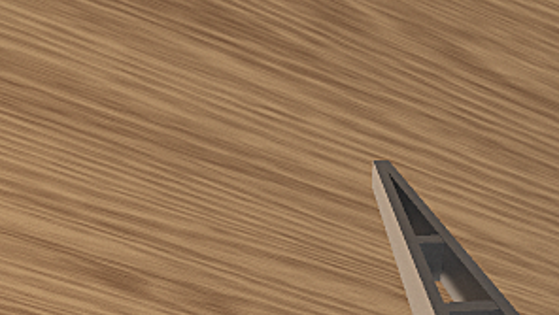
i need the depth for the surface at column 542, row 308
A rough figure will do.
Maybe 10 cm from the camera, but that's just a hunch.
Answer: 34 cm
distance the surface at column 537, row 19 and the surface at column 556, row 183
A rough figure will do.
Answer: 8 cm
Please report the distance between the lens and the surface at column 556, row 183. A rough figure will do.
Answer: 29 cm
